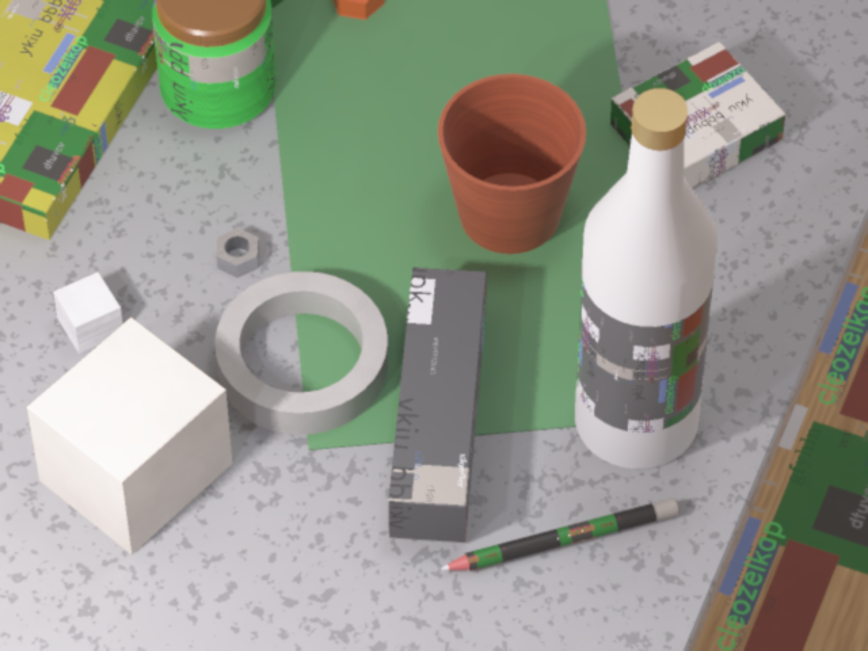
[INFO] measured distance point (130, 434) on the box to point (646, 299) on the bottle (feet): 1
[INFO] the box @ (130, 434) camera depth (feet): 6.9
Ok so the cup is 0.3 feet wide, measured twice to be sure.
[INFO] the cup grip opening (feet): 0.3
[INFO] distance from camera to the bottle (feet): 7.1
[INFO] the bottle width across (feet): 0.3
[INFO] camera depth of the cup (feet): 8
